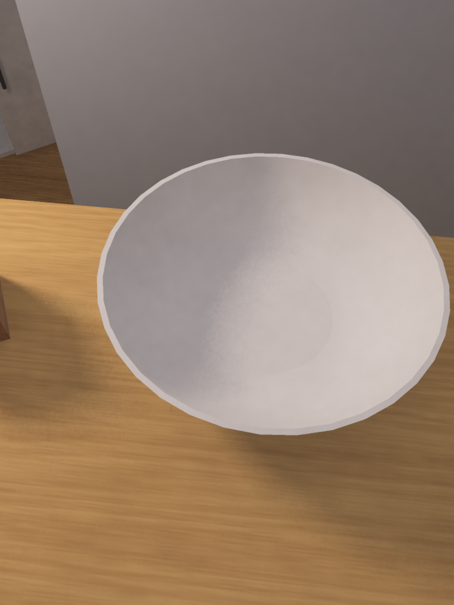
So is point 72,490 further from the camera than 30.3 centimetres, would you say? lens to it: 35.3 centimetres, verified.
yes
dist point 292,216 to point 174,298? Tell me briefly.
Point 292,216 and point 174,298 are 12 centimetres apart.
